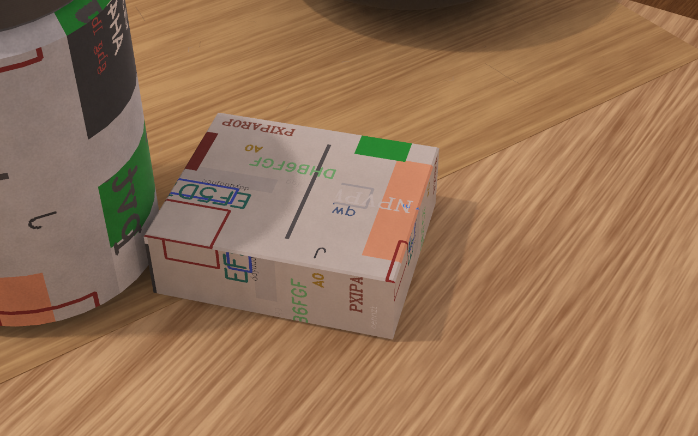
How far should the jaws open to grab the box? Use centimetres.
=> Roughly 9.3cm
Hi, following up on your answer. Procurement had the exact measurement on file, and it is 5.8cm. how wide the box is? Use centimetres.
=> 5.8cm
